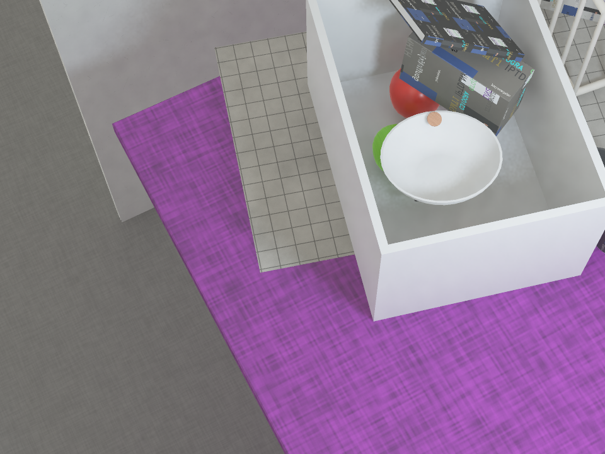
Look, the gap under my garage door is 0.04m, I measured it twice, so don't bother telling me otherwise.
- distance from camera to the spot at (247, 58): 1.7m
